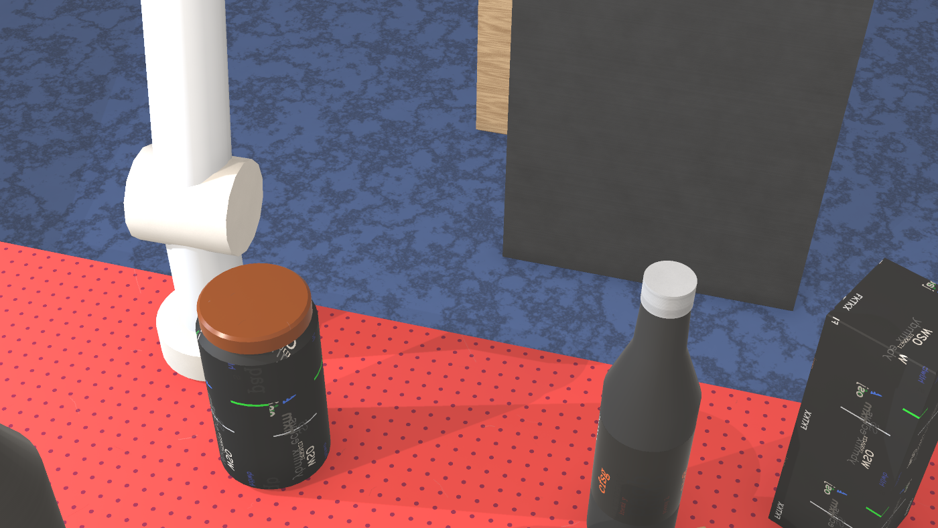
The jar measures 3 inches across.
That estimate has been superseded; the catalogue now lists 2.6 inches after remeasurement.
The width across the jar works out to 2.6 inches.
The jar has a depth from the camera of 26.7 inches.
